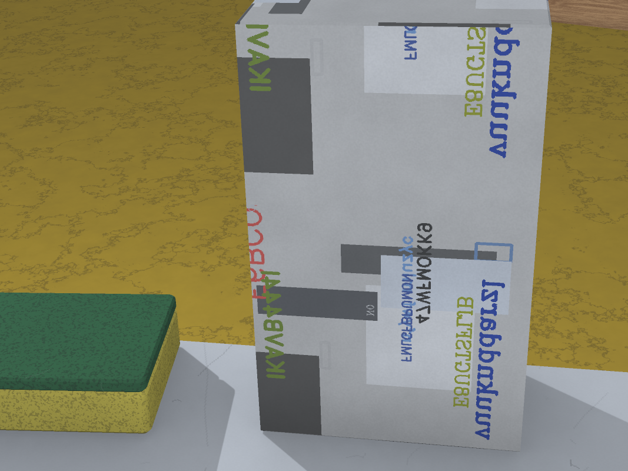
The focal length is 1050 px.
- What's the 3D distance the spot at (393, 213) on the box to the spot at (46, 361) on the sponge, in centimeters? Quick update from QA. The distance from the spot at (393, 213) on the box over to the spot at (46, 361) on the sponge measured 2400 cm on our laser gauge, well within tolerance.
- I think there's been a mix-up: it looks like 16.1 cm, not 2400 cm.
